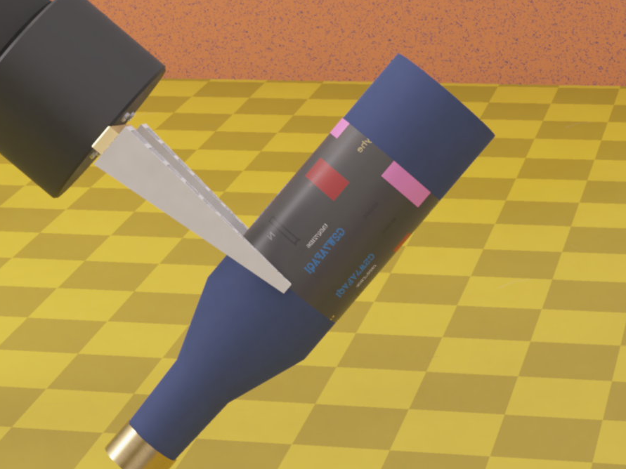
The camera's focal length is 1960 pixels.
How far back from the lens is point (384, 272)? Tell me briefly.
That's 52 inches.
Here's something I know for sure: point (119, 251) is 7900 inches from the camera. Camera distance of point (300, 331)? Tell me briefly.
Roughly 35 inches.
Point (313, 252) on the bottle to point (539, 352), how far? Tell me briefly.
That's roughly 13 inches.
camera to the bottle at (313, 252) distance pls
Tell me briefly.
That's 35 inches.
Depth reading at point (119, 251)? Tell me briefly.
7900 inches can't be right. It looks like about 55 inches.
